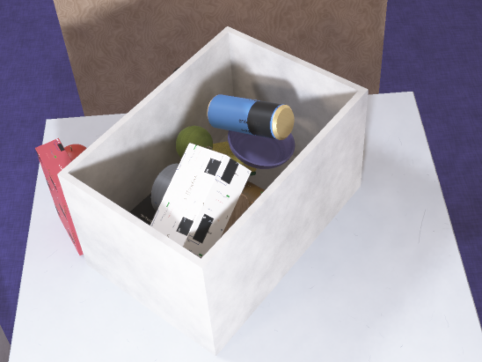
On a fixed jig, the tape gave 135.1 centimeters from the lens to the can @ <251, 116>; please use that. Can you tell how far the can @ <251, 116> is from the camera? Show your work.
Distance = 135.1 cm (as stated)
No estimate is needed, so the answer is 135.1 cm.
